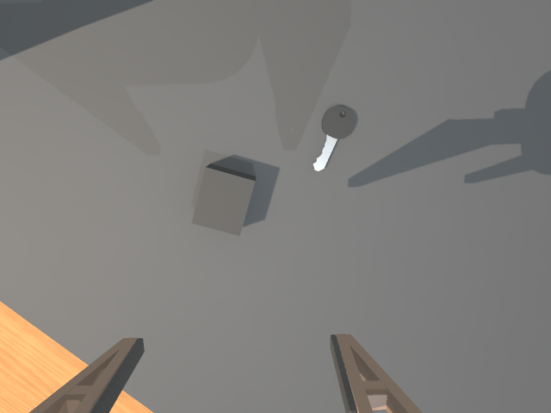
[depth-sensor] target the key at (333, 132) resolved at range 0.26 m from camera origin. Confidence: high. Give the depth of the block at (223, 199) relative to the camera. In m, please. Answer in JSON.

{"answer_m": 0.25}

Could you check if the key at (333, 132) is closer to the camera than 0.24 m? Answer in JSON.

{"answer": false}

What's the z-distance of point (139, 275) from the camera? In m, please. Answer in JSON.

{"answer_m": 0.28}

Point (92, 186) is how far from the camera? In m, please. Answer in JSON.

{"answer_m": 0.27}

